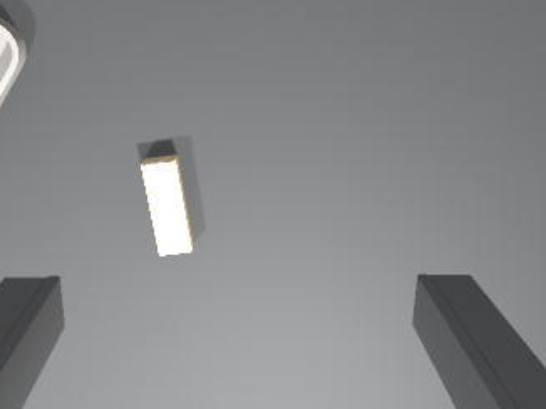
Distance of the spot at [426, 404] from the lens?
Estimated at 18.6in.
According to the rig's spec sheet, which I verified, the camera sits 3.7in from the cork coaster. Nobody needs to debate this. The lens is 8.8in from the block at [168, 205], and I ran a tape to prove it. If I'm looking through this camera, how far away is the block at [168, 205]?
Depth: 8.8in.
